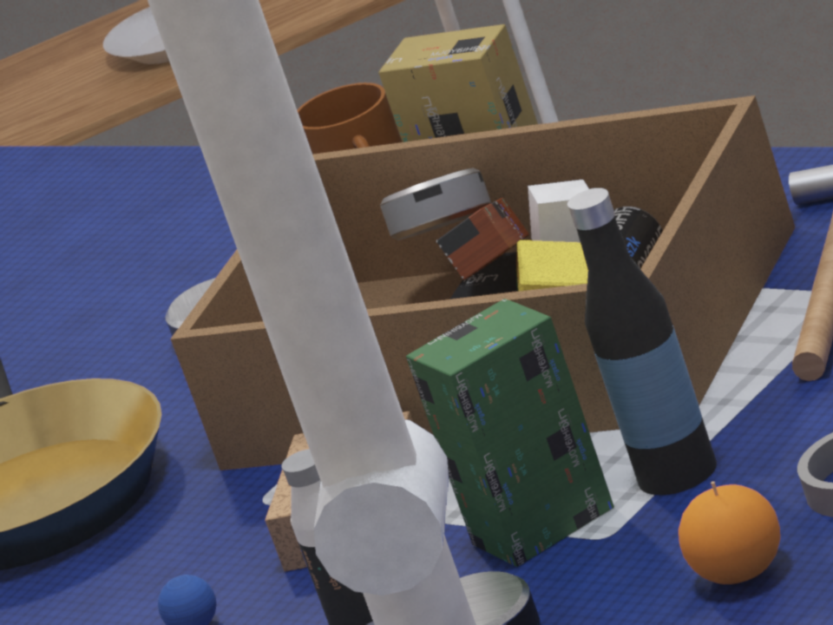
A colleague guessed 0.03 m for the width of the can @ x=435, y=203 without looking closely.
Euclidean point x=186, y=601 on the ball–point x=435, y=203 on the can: 0.46 m
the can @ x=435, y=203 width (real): 0.04 m
